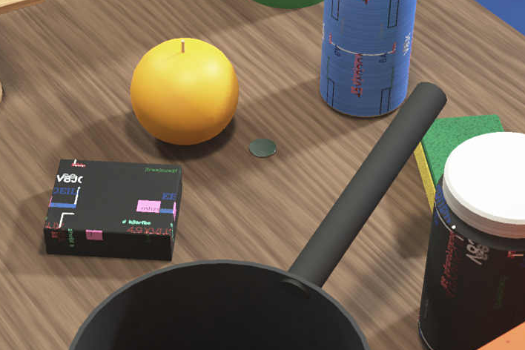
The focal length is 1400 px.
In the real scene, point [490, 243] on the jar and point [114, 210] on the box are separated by 28 centimeters, point to point.
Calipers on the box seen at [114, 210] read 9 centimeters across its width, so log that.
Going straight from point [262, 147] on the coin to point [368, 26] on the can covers 12 centimeters.
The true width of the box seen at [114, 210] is 9 centimeters.
